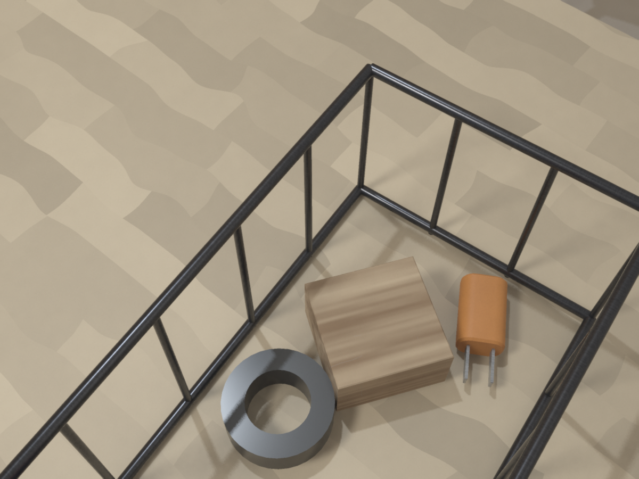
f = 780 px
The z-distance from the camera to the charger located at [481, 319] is 396 mm.
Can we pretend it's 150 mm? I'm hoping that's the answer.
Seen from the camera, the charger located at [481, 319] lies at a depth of 396 mm.
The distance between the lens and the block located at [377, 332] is 376 mm.
